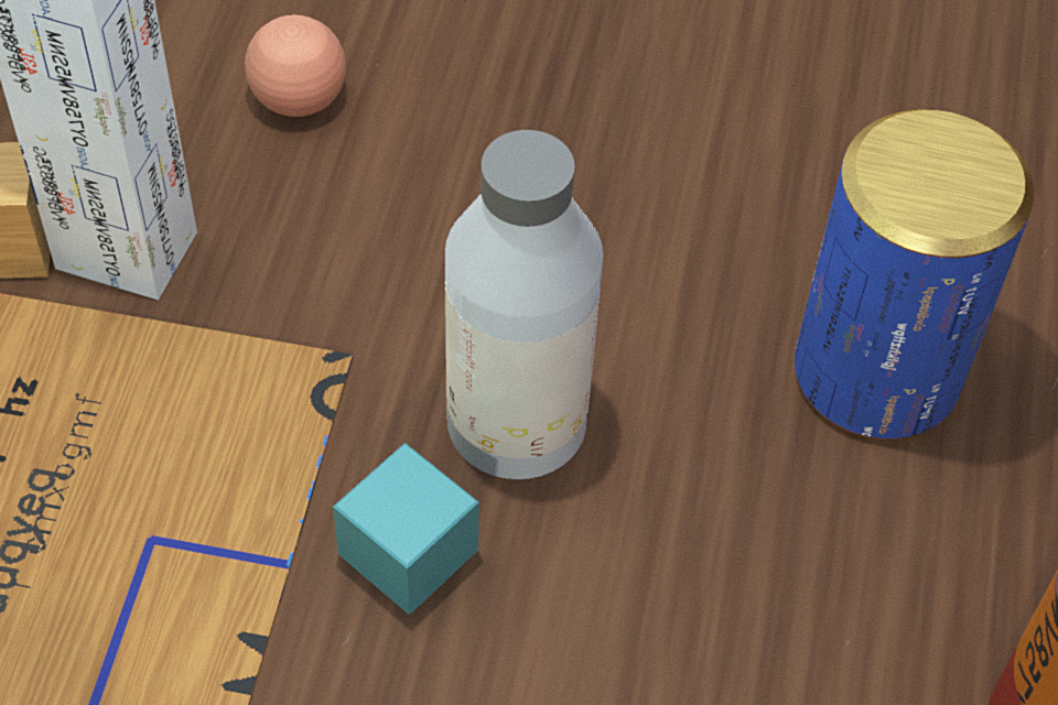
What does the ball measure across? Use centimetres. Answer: About 4.2 cm.
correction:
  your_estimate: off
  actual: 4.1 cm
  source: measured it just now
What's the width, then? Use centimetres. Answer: 4.1 cm wide.
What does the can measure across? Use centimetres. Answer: 6.3 cm
